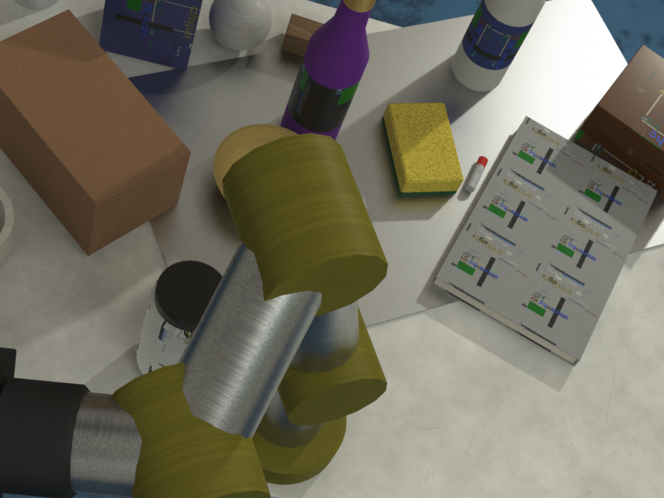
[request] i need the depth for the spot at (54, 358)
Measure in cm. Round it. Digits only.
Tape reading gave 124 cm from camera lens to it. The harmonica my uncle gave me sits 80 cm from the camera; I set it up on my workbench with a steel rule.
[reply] 124
